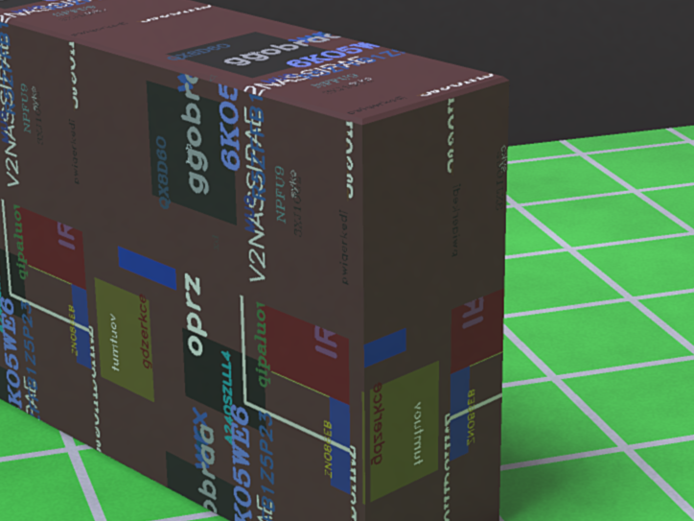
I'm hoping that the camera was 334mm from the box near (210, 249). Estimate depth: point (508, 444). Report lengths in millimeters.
About 426mm.
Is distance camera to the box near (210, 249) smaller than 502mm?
Yes.
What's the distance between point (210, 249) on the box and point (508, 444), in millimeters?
About 94mm.
